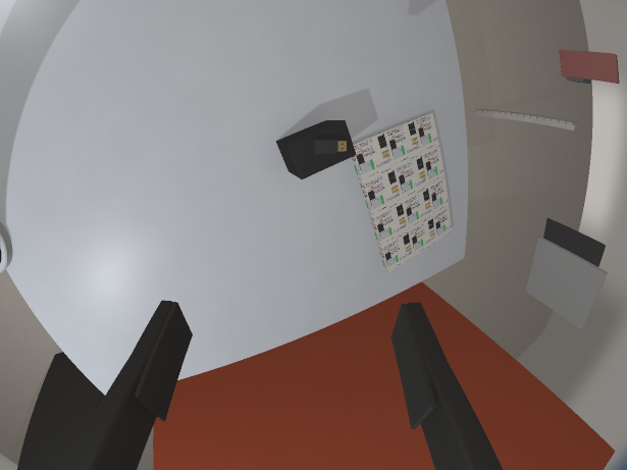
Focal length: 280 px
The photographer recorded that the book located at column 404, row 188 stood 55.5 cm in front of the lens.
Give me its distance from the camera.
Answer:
Depth: 55.5 cm.
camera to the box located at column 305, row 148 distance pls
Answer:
38.8 cm.
